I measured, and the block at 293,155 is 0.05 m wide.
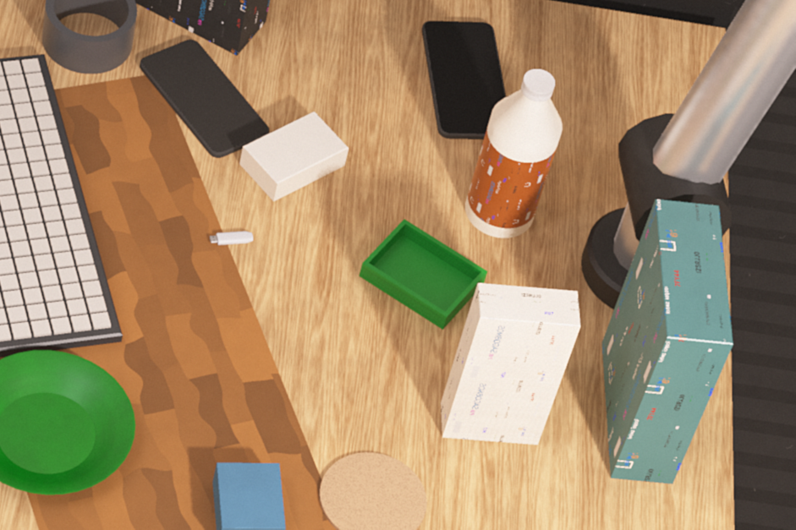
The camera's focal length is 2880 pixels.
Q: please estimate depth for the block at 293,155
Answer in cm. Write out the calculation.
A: Real size = 5.0 cm (from the question)
Edges: (280, 128), (308, 184)
Size in the image = √((308 - 280)² + (184 - 128)²) = 63 px
Depth = focal length × real size / size in the image = 2880 × 5.0 / 63 = 228.6 cm
